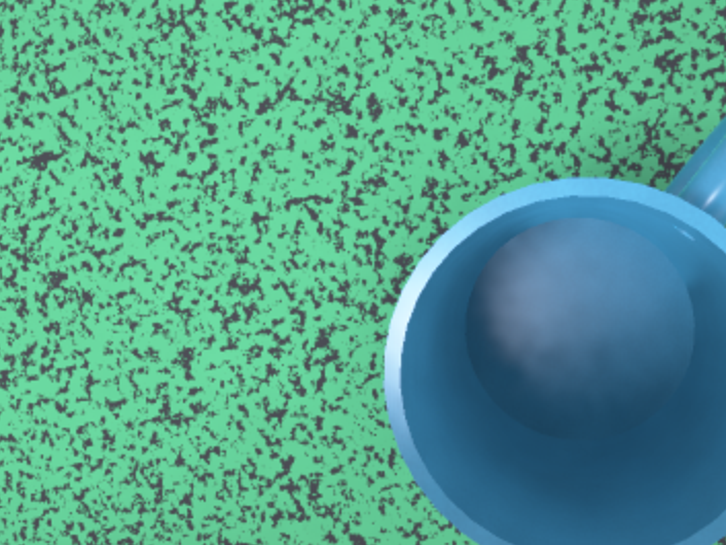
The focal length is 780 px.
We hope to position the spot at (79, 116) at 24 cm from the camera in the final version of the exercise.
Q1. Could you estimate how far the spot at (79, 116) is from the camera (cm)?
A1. 26

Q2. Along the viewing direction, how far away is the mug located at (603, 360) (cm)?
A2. 21.5

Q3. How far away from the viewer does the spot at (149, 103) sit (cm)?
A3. 25.3

